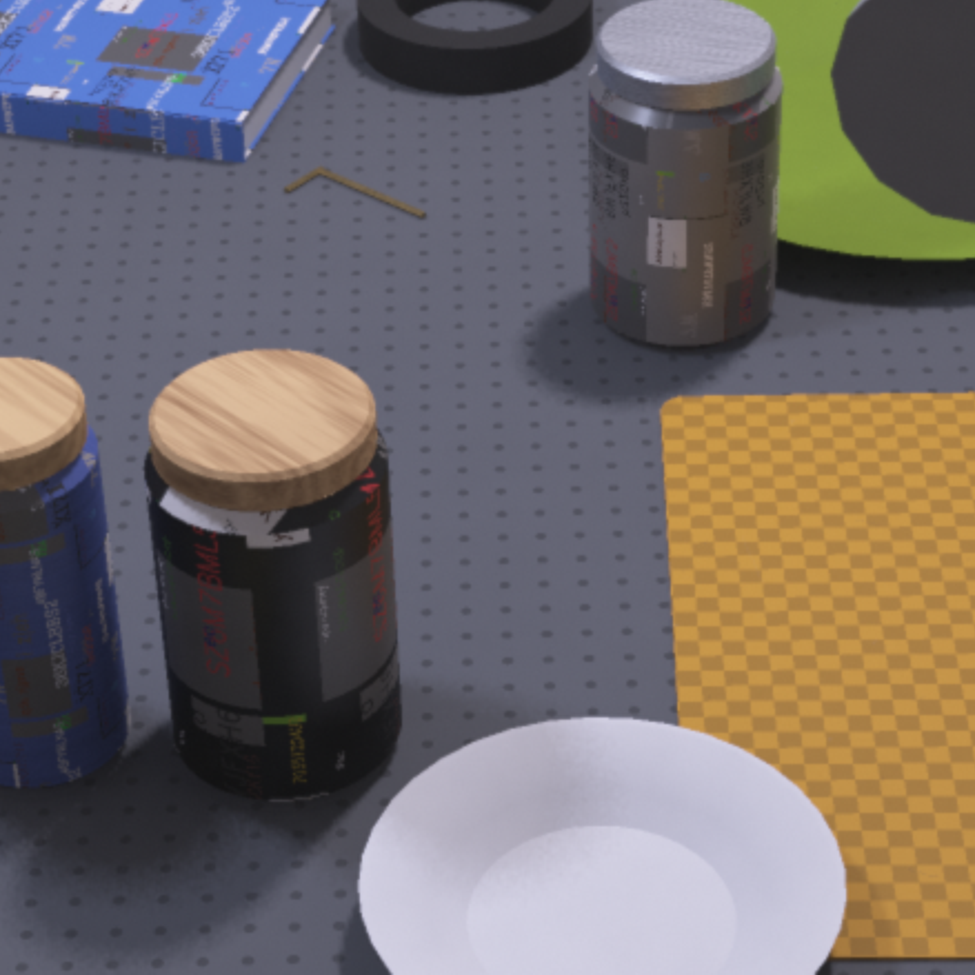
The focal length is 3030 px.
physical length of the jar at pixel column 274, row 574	0.149 meters
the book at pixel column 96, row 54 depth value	1.392 meters
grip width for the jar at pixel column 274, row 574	0.075 meters
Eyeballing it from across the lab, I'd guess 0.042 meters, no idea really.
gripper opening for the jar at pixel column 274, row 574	0.075 meters
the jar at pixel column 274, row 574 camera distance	0.944 meters
